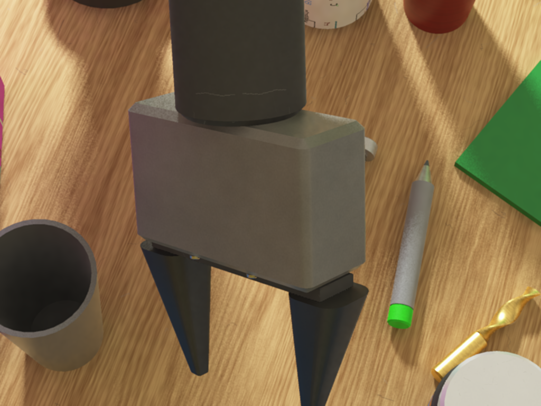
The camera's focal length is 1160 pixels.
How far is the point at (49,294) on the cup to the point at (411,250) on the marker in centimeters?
22.6 centimetres.
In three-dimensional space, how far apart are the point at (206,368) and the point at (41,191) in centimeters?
25.9 centimetres.
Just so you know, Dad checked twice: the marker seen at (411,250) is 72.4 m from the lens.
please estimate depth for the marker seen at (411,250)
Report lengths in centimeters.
Roughly 72.4 centimetres. The 72.4 m figure must have the wrong number or unit.
